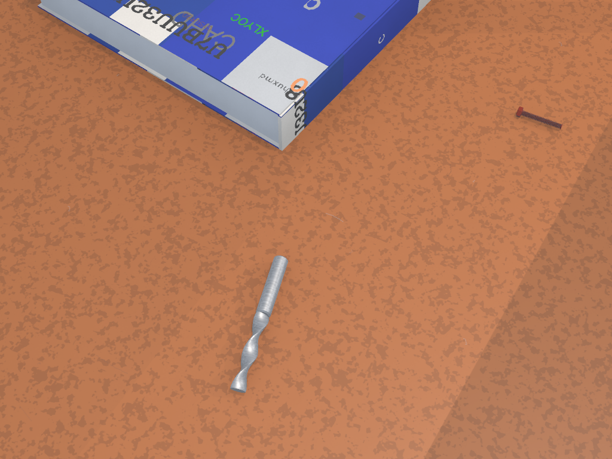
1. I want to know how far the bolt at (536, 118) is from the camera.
It's about 17.4 inches away.
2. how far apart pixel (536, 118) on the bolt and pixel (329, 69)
roughly 4.2 inches
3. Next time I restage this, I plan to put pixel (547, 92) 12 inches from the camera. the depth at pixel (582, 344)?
Depth: 14.8 inches.
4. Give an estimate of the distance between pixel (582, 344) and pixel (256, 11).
Straight line: 8.8 inches.
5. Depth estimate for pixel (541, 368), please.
I'd say 14.5 inches.
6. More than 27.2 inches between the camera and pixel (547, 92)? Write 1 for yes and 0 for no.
0
